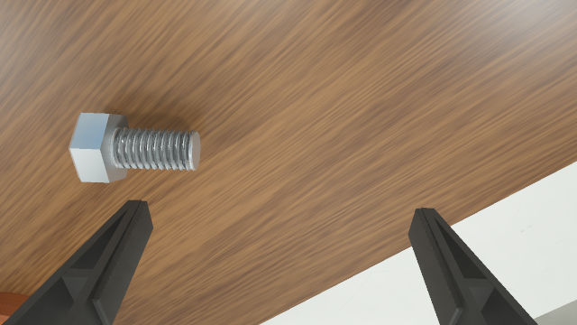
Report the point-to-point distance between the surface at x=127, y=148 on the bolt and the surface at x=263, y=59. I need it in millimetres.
approximately 74 mm
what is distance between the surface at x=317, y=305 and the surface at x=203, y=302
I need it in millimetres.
approximately 85 mm
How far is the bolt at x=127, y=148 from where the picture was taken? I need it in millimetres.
approximately 167 mm
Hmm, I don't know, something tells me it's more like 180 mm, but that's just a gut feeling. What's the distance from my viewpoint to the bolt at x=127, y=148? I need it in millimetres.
approximately 167 mm
